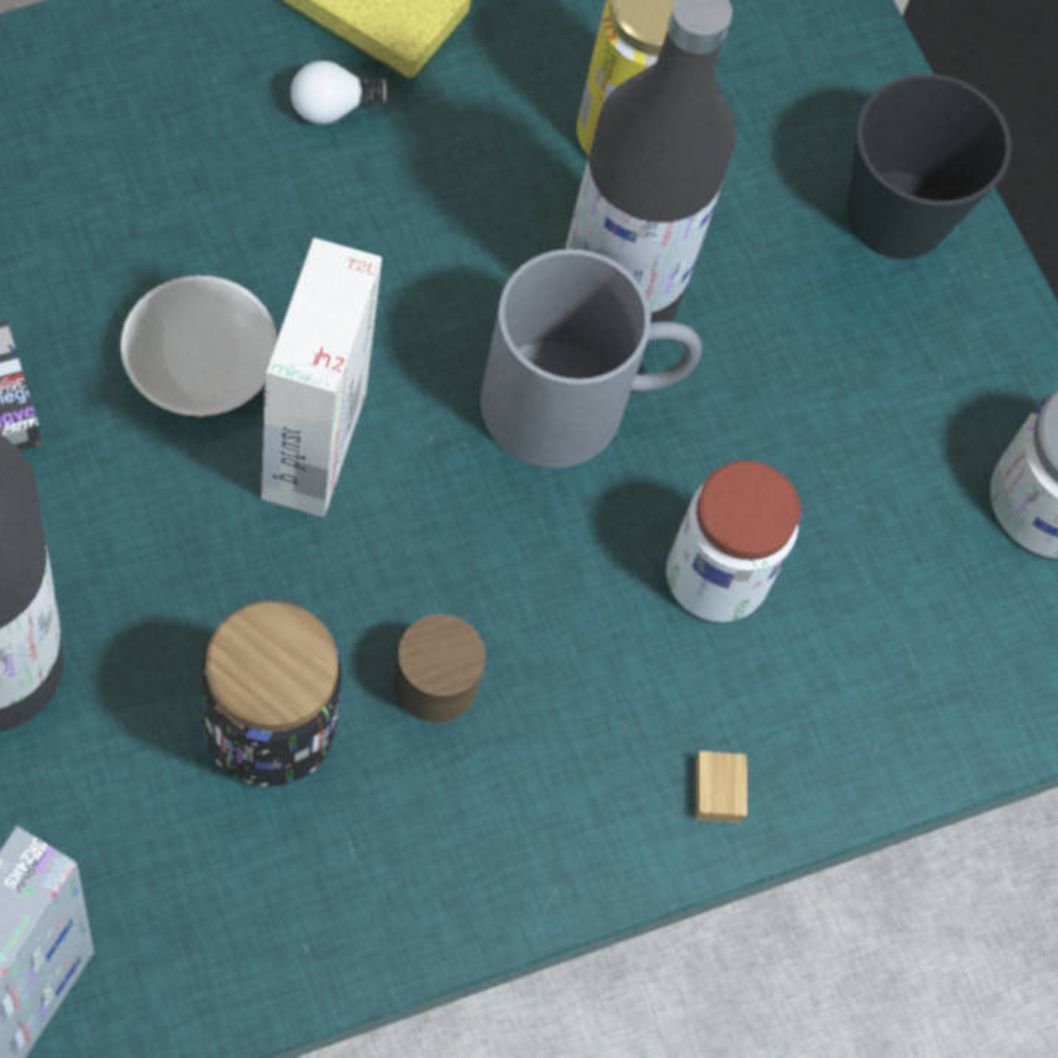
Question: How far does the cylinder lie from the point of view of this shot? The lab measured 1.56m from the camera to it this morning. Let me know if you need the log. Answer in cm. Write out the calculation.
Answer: Depth ≈ 156.0 cm (from the question)
There's nothing to calculate: the depth is 156.0 cm.
